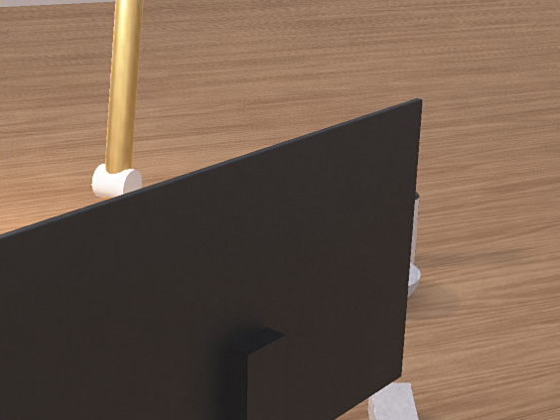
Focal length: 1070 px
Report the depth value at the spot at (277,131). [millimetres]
2628 mm
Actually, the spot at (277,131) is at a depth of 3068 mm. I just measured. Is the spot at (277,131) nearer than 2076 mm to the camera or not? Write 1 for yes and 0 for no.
0
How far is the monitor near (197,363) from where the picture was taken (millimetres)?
1158 mm
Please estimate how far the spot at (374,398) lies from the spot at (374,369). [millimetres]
176 mm
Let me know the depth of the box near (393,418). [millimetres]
1567 mm
